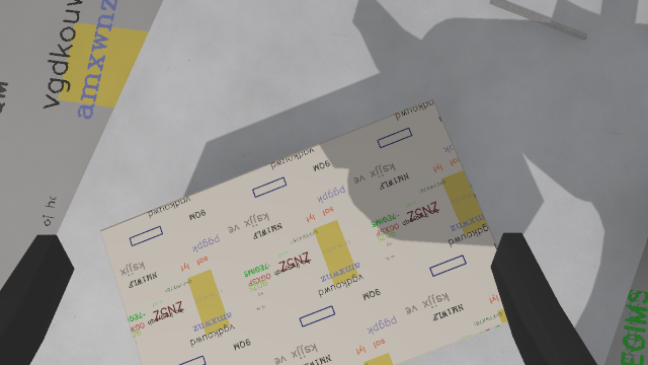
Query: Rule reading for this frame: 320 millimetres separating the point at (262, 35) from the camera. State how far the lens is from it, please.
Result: The depth is 320 millimetres.
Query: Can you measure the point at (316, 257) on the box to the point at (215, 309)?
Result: 50 millimetres
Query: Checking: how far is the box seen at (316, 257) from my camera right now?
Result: That's 220 millimetres.
